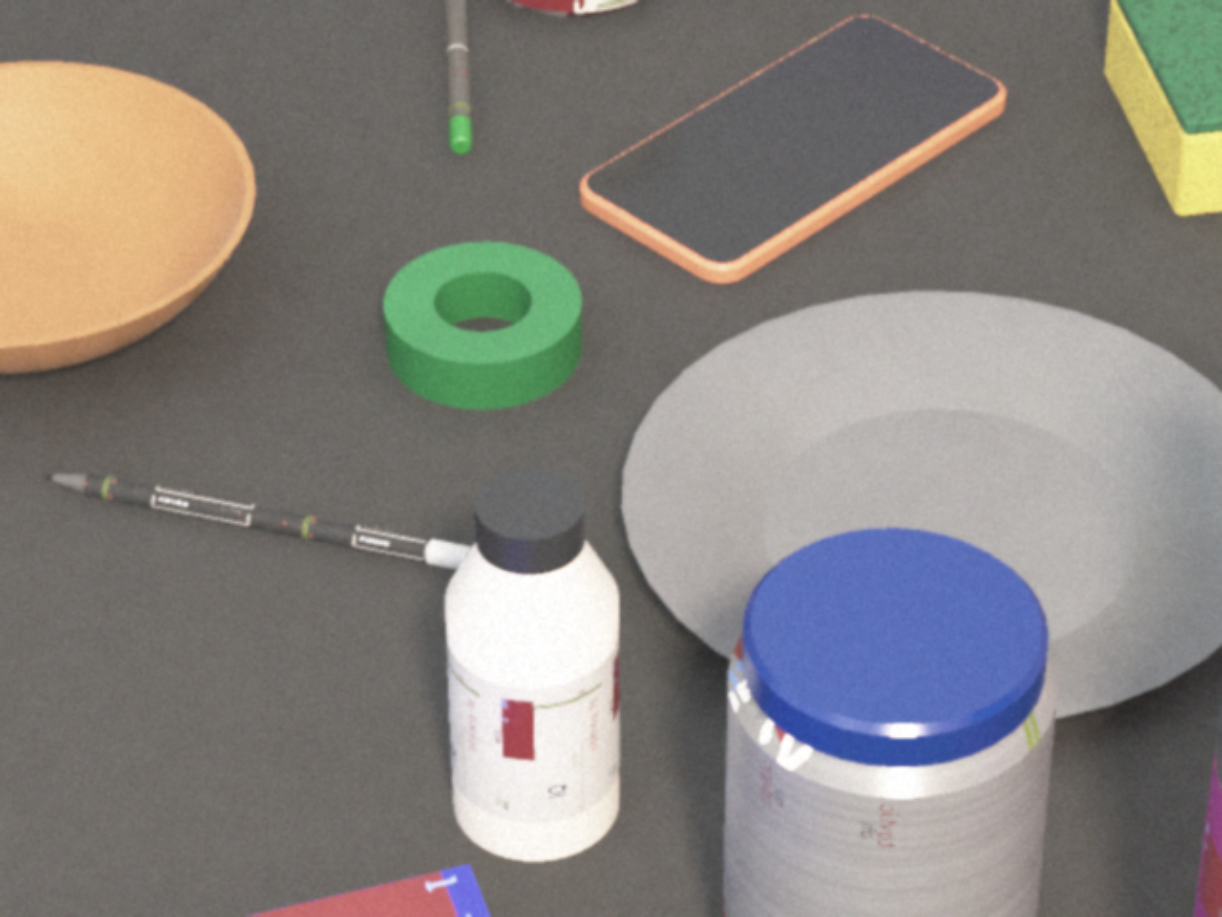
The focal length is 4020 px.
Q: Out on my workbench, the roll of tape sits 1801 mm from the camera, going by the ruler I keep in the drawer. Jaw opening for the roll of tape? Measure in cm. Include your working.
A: Distance from the camera ≈ 180.1 cm (your figure)
Opposite edges: (386, 325), (581, 325)
Apparent span = 581 - 386 = 195 px
Physical span = distance from the camera * apparent span / focal length = 180.1 * 195 / 4020 = 8.7 cm
